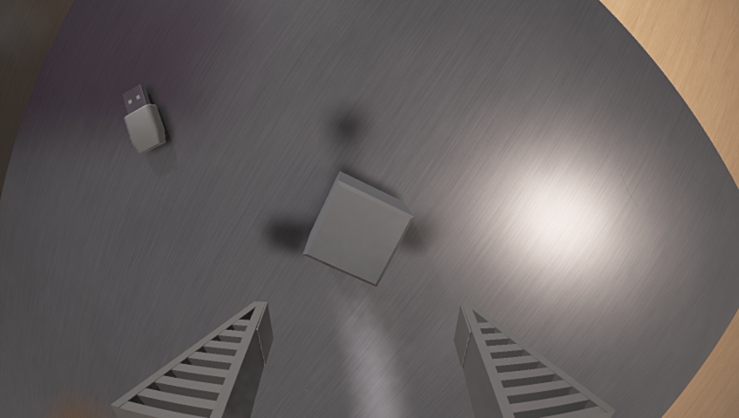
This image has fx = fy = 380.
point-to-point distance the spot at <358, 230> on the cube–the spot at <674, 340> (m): 0.273
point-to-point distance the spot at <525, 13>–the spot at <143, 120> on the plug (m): 0.197
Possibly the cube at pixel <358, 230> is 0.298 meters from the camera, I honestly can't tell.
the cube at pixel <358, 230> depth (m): 0.147
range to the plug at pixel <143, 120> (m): 0.155
